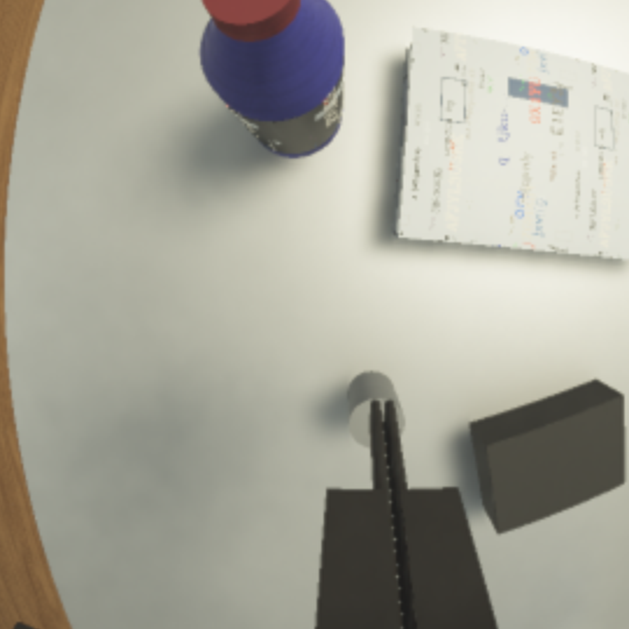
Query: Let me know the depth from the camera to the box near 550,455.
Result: 24.9 centimetres.
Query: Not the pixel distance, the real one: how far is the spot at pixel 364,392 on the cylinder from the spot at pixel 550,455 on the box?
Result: 13 centimetres.
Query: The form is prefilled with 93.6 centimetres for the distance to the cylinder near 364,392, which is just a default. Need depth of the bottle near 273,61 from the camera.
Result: 13.3 centimetres.
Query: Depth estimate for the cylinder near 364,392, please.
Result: 24.9 centimetres.
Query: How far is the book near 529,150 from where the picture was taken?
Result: 22.3 centimetres.
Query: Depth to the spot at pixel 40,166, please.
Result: 27.3 centimetres.
